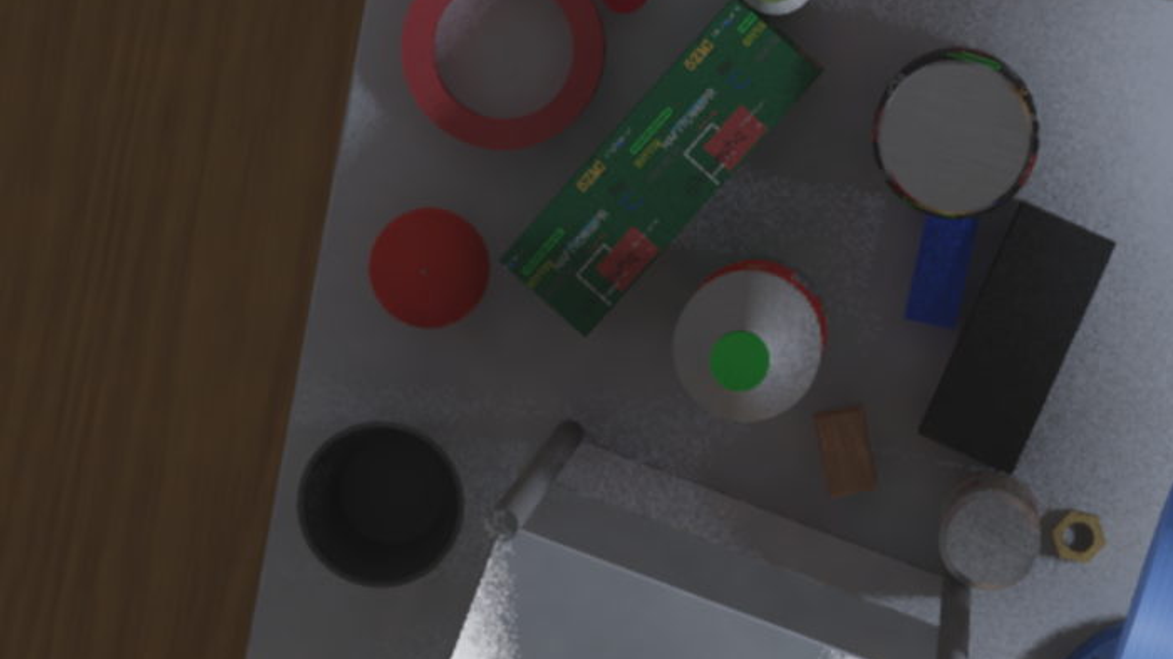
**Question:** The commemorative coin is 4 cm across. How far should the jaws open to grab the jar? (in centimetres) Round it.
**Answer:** 9

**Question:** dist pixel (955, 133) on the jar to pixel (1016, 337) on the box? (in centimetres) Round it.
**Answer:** 15

